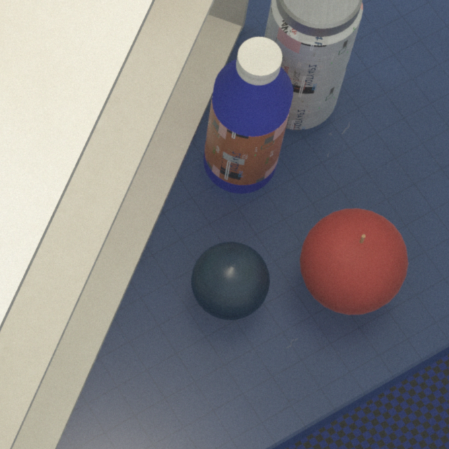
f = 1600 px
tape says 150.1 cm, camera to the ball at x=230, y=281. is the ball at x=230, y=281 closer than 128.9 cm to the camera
nope
